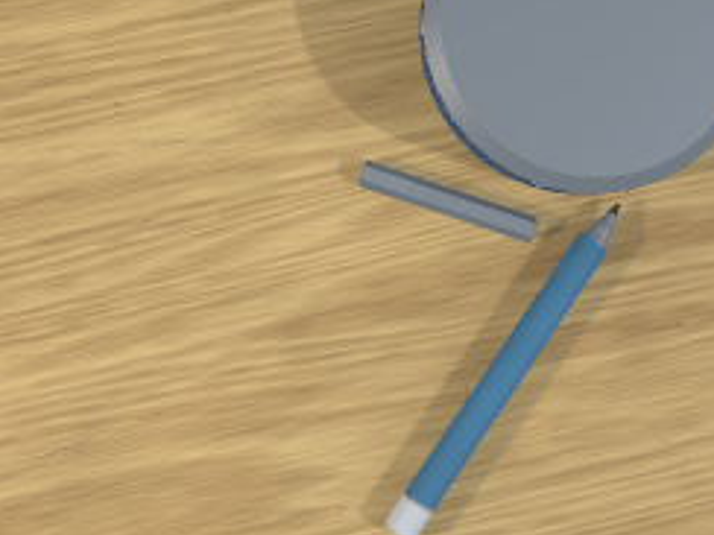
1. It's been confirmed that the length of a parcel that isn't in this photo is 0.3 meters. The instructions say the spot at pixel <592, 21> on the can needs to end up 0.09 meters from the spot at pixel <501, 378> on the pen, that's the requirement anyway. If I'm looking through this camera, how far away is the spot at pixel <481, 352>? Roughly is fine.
0.4 meters.
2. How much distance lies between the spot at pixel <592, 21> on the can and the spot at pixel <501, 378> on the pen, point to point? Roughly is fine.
0.1 meters.
